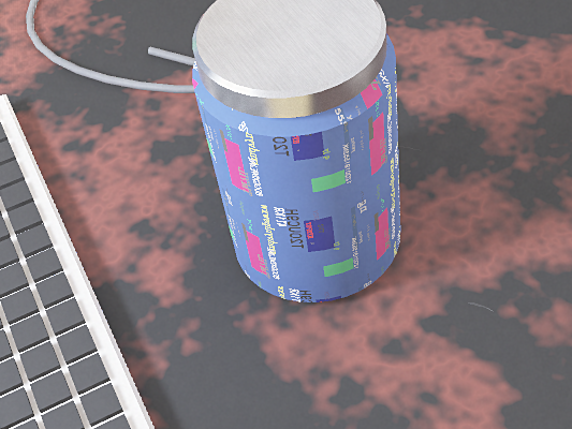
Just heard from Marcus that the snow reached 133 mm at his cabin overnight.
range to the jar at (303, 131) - 375 mm
